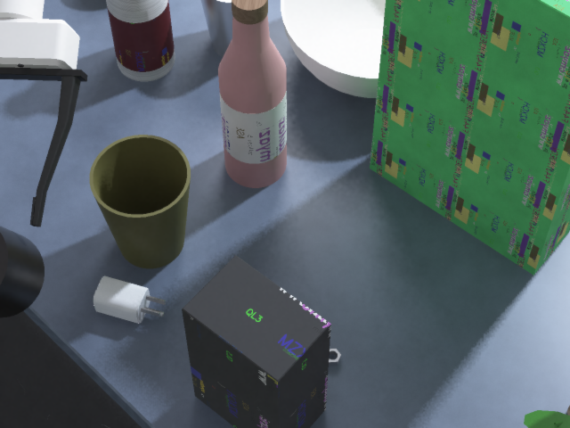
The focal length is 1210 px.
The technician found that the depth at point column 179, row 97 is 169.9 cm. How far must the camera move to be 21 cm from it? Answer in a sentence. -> Going by the figure you gave, it's 148.9 cm.
